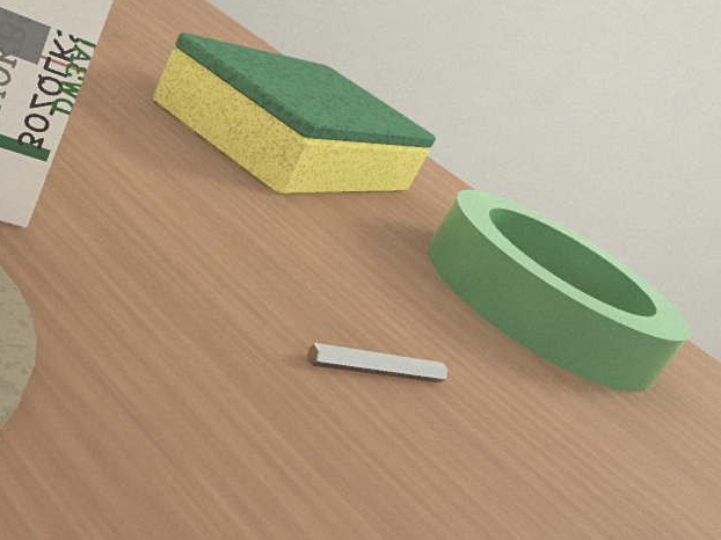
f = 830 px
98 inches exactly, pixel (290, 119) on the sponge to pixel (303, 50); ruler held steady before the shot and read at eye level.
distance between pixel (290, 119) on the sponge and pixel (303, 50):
98 inches
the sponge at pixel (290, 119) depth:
10 inches
